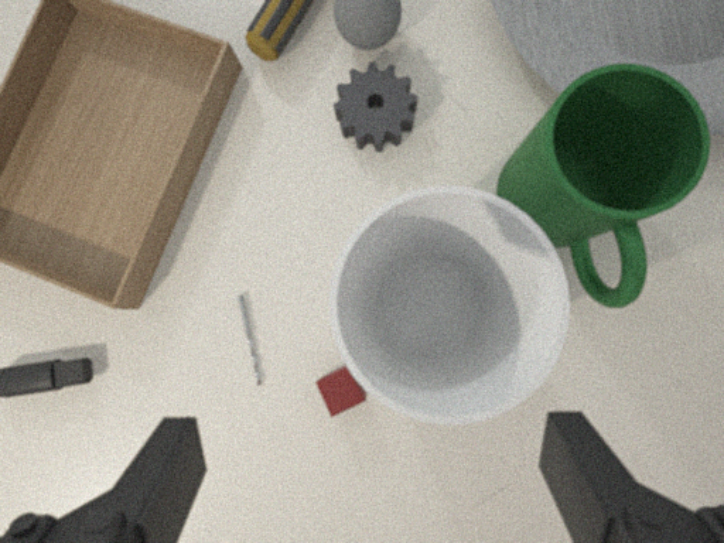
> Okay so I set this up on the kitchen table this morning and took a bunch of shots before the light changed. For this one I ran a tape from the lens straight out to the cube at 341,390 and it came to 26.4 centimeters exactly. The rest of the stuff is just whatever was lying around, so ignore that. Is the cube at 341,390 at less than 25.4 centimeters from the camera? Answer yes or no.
No
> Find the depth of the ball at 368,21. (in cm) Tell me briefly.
The ball at 368,21 has a depth from the camera of 27.1 centimeters.
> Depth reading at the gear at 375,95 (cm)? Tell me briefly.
The gear at 375,95 is at a depth of 28.8 centimeters.
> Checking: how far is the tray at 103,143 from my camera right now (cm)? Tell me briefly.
The tray at 103,143 sits 30.7 centimeters from the camera.
